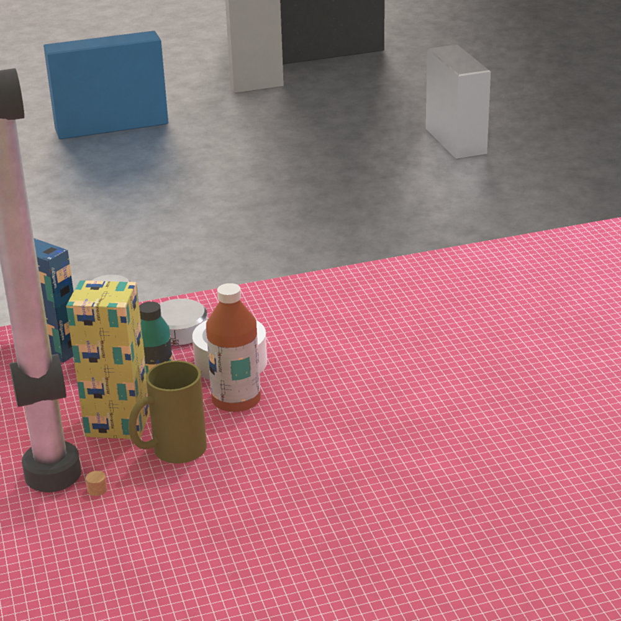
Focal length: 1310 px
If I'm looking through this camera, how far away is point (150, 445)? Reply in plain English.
The camera sees point (150, 445) at a depth of 5.4 ft.
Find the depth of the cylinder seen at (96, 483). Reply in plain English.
The cylinder seen at (96, 483) has a depth from the camera of 5.3 ft.
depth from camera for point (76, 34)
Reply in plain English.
Point (76, 34) is at a depth of 16.4 ft.
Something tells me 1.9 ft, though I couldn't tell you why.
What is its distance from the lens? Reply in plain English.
Point (76, 34) sits 16.4 ft from the camera.
